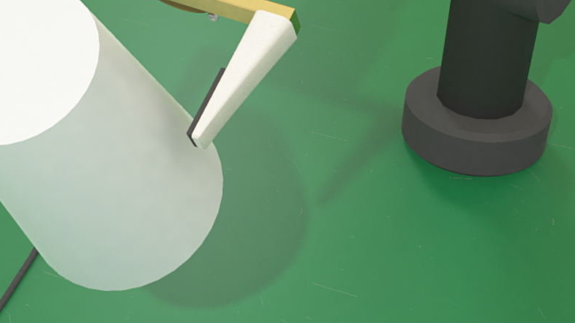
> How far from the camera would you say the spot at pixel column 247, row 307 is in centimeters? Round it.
59
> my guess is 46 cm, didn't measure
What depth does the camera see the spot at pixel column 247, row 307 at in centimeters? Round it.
59
